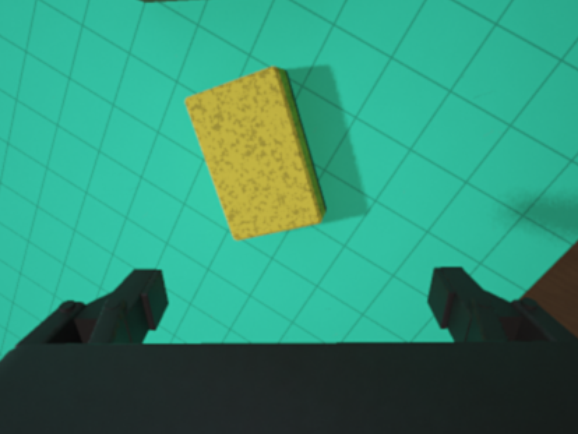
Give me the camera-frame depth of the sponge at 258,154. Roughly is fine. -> 23 centimetres
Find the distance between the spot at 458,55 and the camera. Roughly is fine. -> 20 centimetres
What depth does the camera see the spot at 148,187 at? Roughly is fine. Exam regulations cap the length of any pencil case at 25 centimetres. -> 29 centimetres
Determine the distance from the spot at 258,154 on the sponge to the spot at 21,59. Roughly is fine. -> 22 centimetres
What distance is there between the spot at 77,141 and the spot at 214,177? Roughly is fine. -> 14 centimetres
